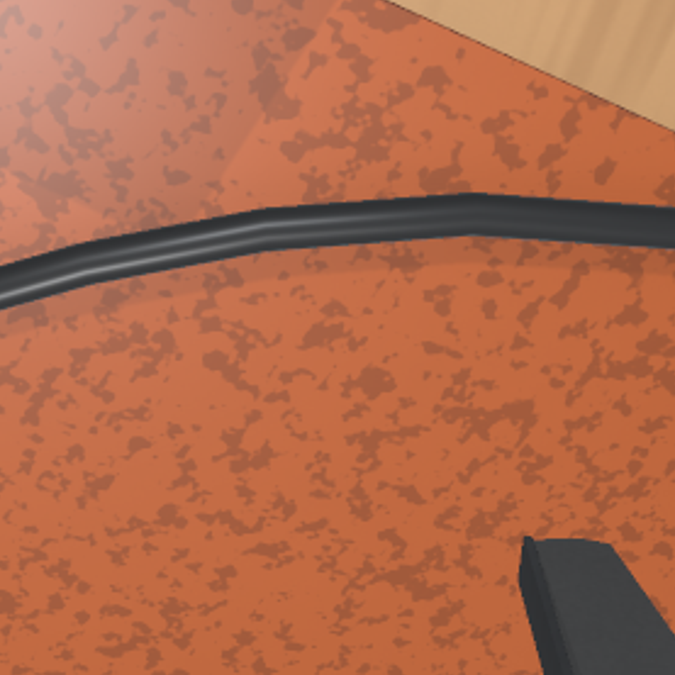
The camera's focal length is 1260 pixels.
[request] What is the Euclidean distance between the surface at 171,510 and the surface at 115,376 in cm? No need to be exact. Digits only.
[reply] 3
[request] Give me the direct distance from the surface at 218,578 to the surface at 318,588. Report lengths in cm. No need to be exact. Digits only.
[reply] 2
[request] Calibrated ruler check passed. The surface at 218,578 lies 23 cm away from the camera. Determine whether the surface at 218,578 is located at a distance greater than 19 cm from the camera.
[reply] yes
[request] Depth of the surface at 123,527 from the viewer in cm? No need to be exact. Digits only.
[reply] 22
